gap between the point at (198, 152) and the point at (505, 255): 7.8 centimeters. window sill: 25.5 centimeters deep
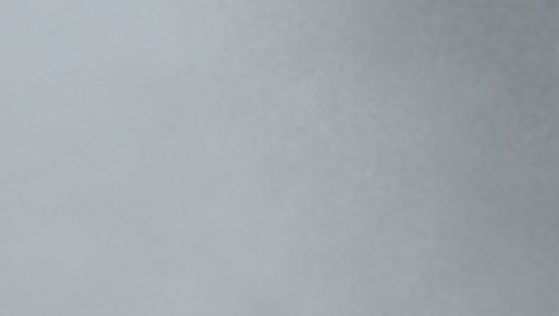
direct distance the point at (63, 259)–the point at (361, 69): 8 centimeters.
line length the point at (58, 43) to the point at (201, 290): 7.5 centimeters.
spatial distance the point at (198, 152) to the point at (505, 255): 7.8 centimeters.
